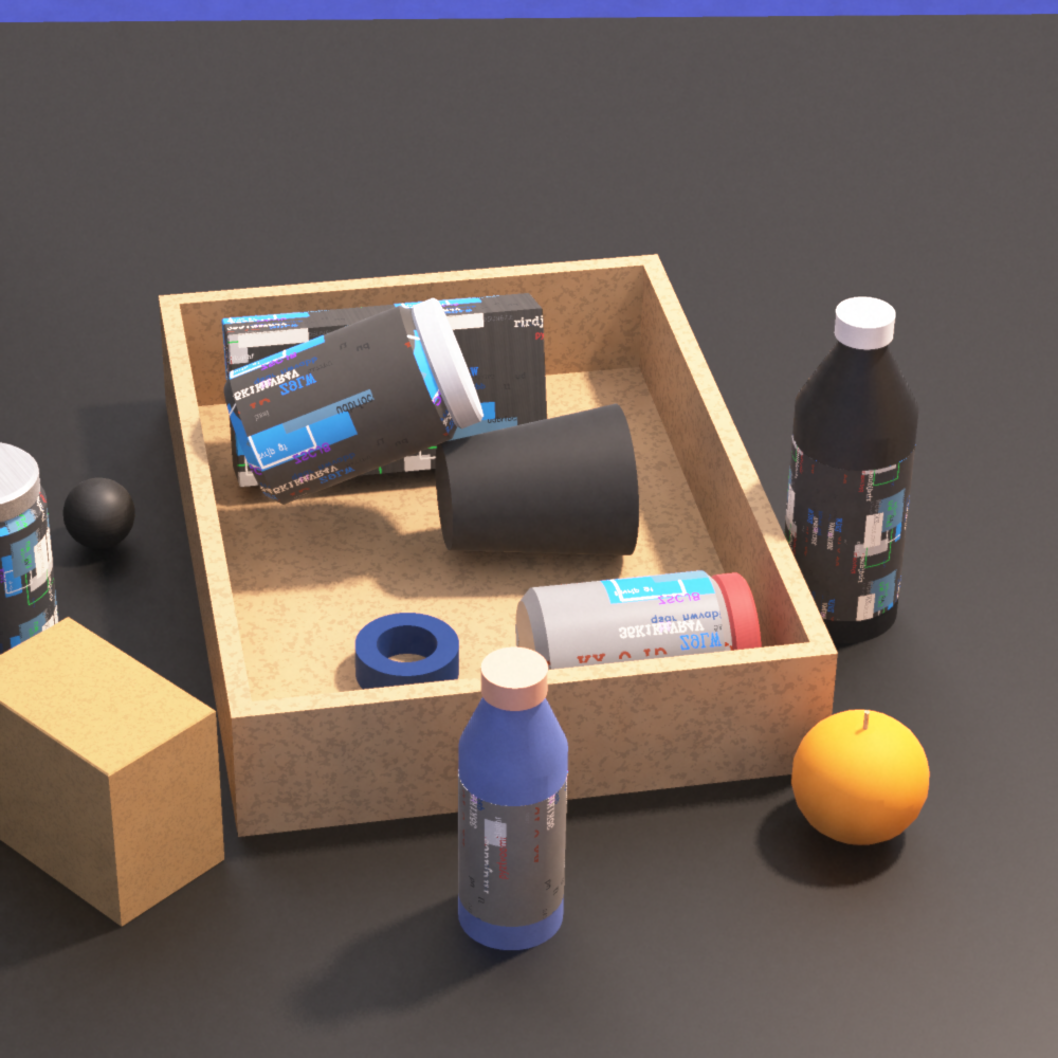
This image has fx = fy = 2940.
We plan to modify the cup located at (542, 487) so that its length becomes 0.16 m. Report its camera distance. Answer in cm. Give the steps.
Physical size: about 11.3 cm
Edges: (436, 490), (637, 478)
Size in the image = sqrt((637 - 436)^2 + (490 - 478)^2) = 201 px
Depth = focal length * physical size / size in the image = 2940 * 11.3 / 201 = 165.3 cm
